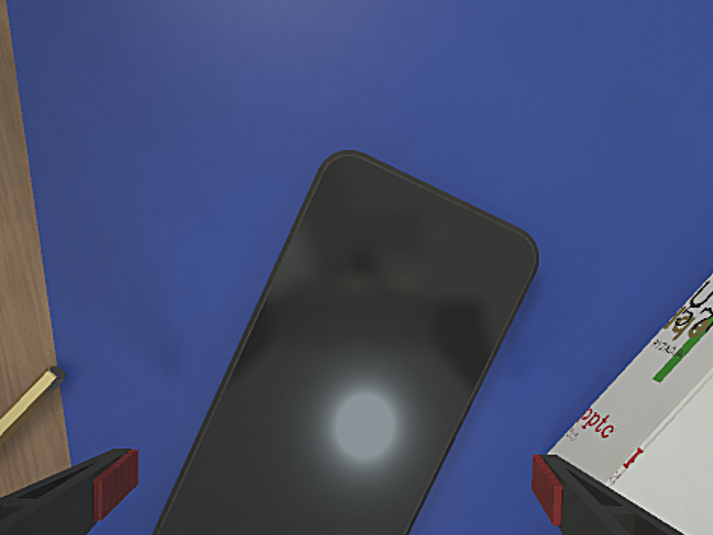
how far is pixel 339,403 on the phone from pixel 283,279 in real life 0.039 meters
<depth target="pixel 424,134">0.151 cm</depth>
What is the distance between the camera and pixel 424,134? It looks closer to 0.151 meters, so I'd double-check that 0.151 cm.
